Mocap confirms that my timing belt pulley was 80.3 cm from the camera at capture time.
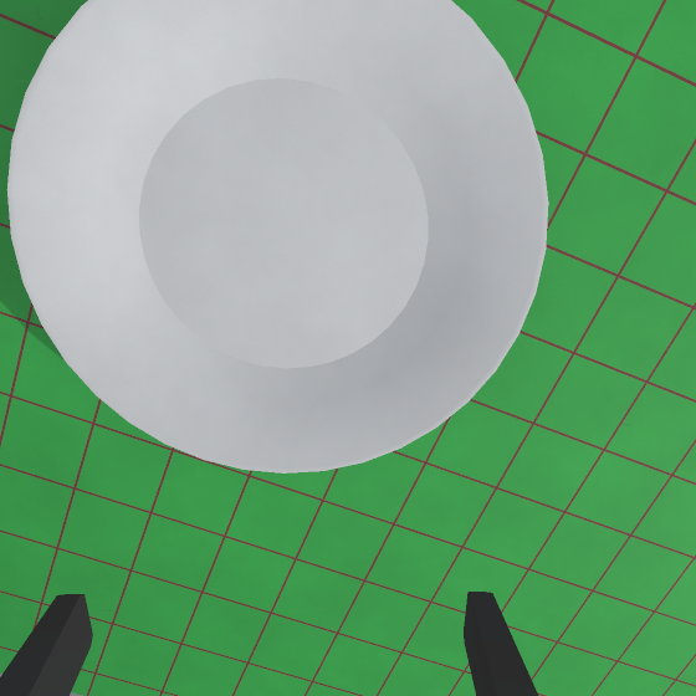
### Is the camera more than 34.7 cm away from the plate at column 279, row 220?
No.

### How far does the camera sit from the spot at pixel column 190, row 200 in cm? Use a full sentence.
The range from the camera to the spot at pixel column 190, row 200 is 29.5 cm.

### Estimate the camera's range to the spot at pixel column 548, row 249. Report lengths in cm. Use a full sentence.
The spot at pixel column 548, row 249 is at a depth of 30.9 cm.

